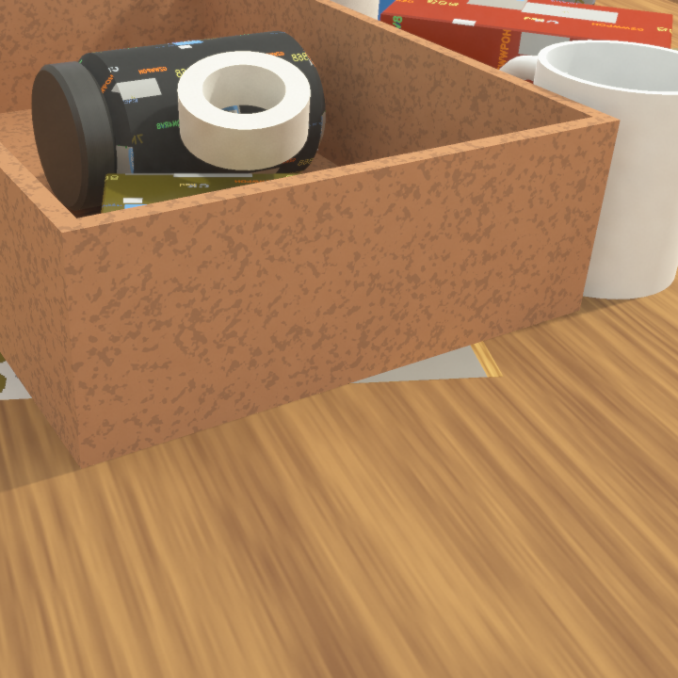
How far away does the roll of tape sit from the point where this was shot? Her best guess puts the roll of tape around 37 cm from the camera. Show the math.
Physical size ≈ 4.8 cm
Edge pixels: (179, 110), (308, 110)
Size in pixels = 308 - 179 = 129 px
Focal length ≈ 1040 px
Depth = focal length × physical size / size in pixels = 1040 × 4.8 / 129 = 38.7 cm
